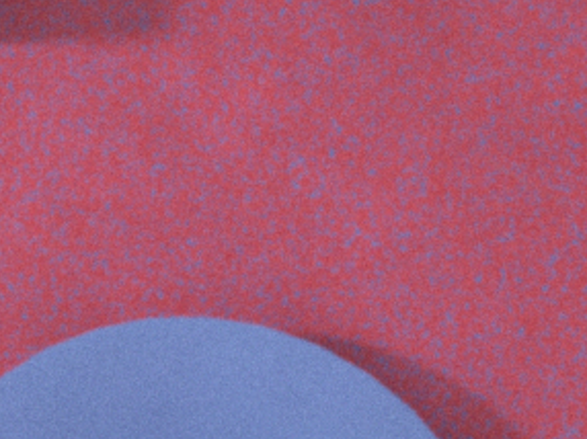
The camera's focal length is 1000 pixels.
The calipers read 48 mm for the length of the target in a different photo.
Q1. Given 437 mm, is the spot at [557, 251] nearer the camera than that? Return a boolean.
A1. True

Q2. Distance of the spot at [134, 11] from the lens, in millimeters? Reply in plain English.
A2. About 356 mm from the camera.

